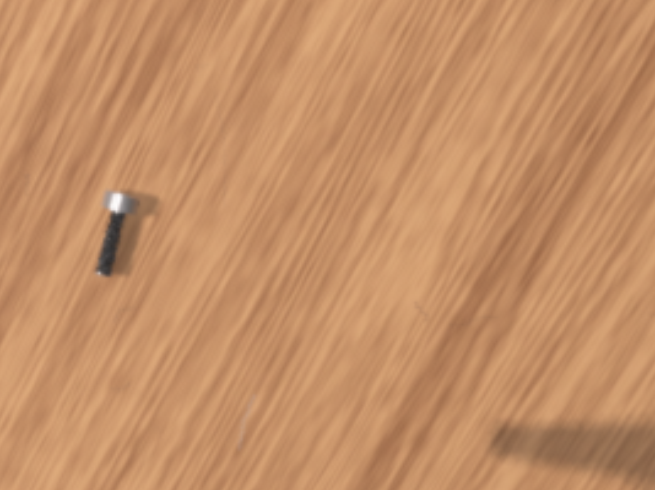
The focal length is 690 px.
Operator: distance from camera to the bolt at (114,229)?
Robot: around 171 millimetres
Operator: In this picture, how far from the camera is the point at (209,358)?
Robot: around 182 millimetres
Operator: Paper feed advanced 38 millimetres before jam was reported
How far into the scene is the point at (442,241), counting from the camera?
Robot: around 191 millimetres
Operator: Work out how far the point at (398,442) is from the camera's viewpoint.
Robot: around 191 millimetres
